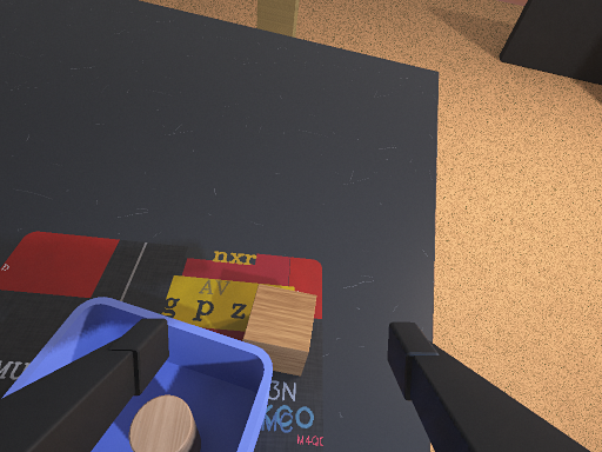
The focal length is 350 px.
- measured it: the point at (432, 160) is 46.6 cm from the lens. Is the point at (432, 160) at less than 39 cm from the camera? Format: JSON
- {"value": false}
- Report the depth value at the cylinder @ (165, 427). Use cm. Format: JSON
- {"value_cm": 17.8}
